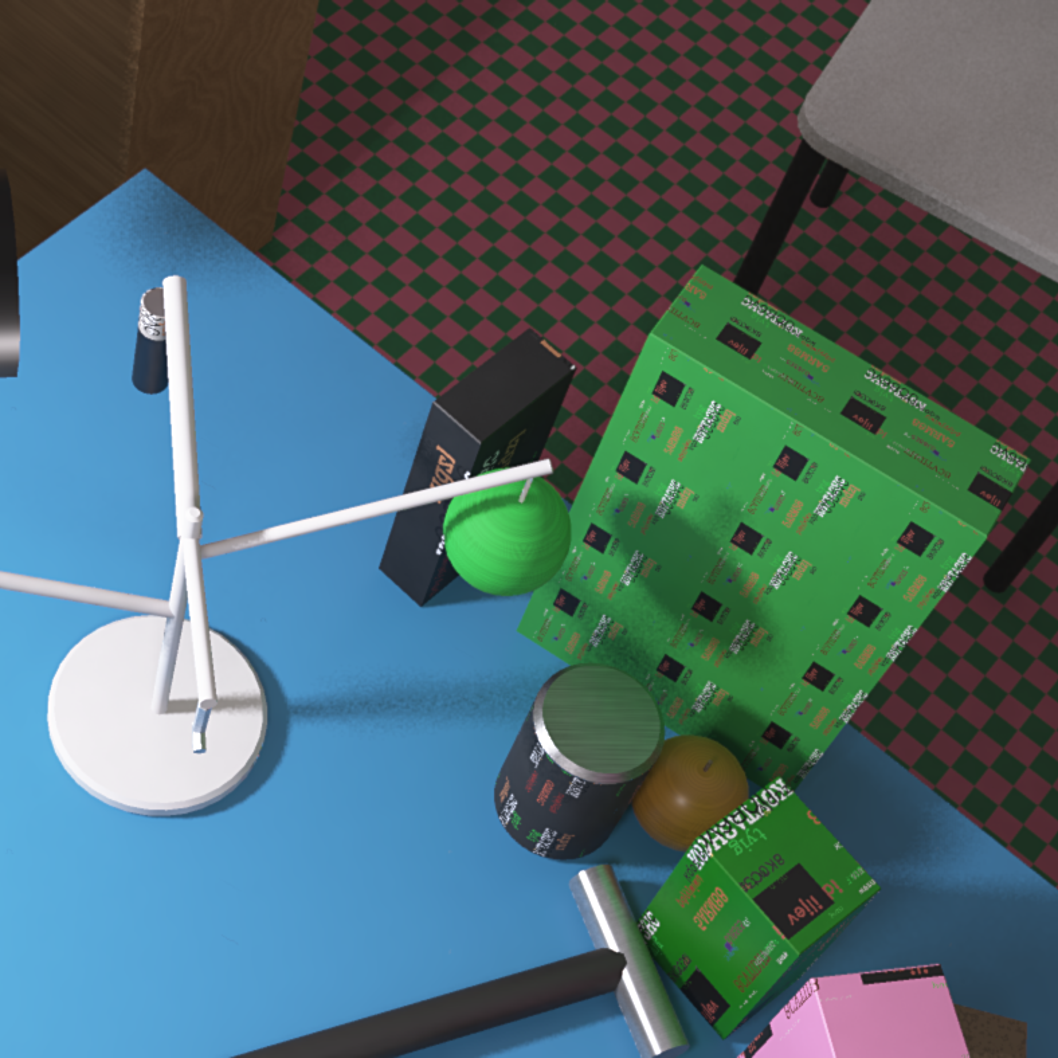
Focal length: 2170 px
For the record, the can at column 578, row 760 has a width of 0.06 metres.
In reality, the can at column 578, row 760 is 0.06 metres wide.
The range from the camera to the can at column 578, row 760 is 0.98 metres.
